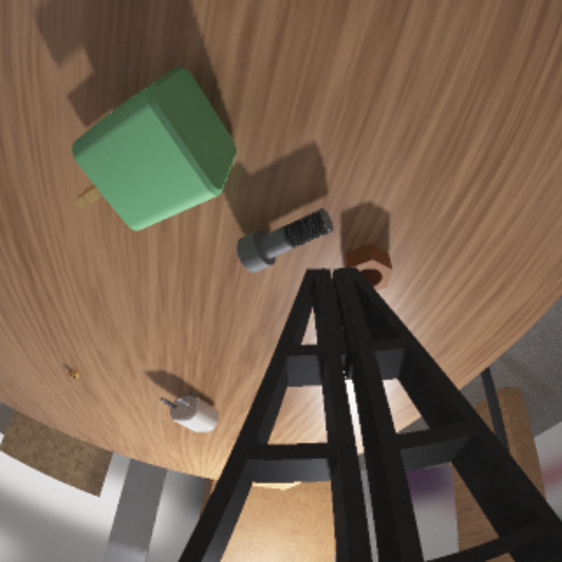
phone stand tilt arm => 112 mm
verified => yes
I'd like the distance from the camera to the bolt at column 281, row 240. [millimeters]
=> Around 131 mm
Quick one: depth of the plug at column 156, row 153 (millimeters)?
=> Around 84 mm
